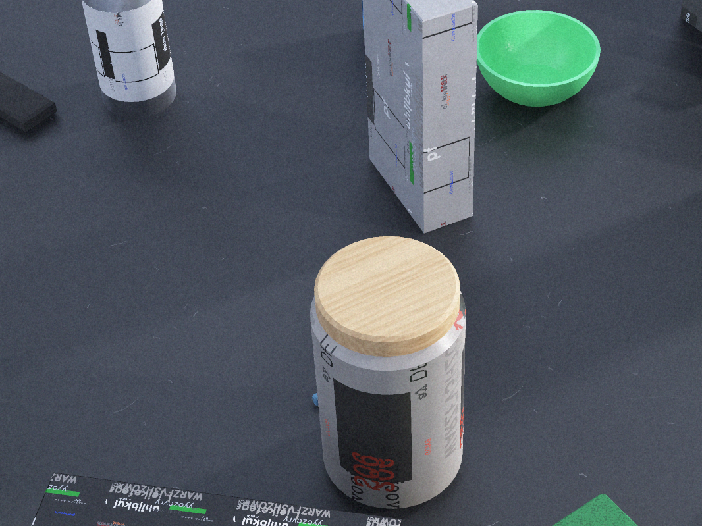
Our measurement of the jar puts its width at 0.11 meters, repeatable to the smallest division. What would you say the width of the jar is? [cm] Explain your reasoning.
Physical size ~ 11.0 cm (given)
So the width is 11.0 cm.
